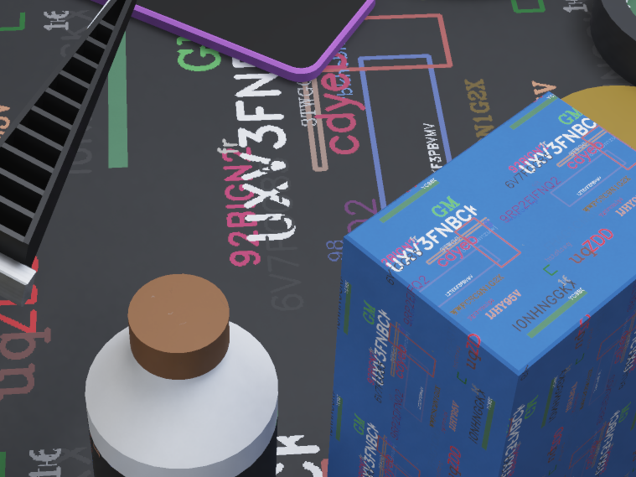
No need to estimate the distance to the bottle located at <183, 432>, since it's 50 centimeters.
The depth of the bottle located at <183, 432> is 50 centimeters.
